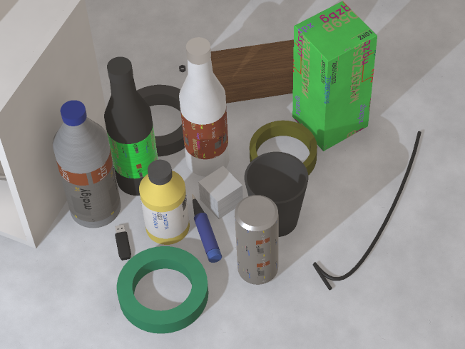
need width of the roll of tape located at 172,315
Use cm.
11
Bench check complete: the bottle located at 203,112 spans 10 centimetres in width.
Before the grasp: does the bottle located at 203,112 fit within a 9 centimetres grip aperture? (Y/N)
N
